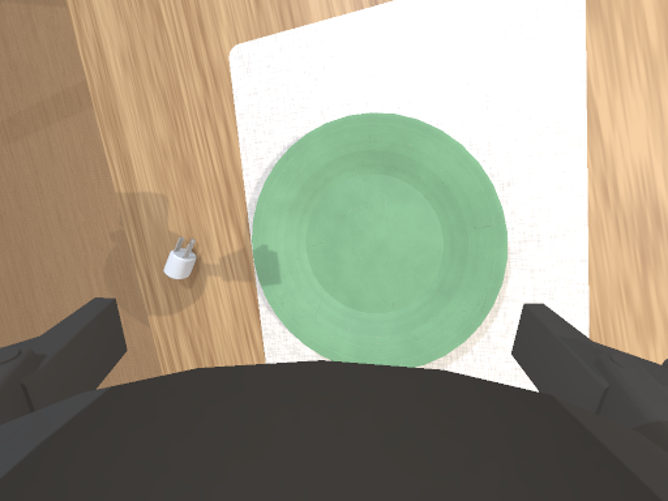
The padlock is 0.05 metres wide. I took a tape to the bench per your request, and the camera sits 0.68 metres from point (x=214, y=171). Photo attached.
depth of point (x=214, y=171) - 0.68 metres.
